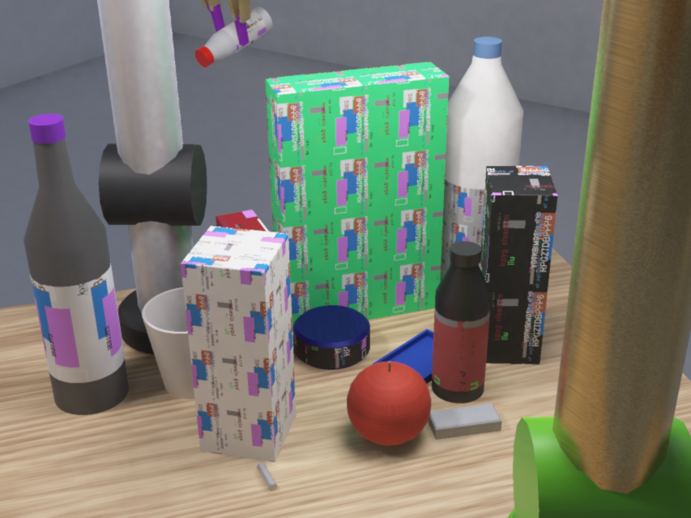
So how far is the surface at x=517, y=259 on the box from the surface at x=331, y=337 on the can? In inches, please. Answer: 8.4 inches
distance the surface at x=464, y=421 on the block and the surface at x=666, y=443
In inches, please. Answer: 10.9 inches
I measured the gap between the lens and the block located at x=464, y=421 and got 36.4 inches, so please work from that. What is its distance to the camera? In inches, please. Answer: 36.4 inches
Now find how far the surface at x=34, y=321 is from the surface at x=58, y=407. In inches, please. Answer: 7.2 inches
